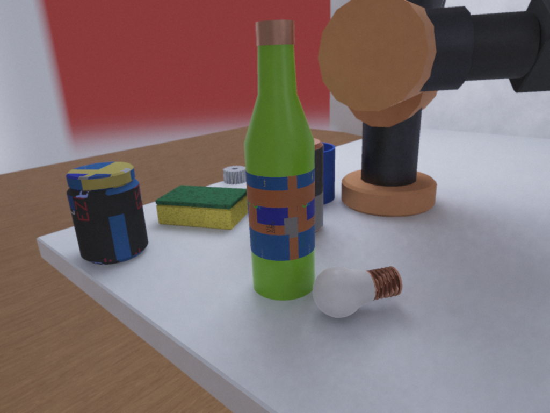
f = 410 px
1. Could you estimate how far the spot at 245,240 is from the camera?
48.8 cm
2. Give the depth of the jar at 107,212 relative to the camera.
41.9 cm
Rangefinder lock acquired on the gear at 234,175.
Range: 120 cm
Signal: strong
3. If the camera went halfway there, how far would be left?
60 cm
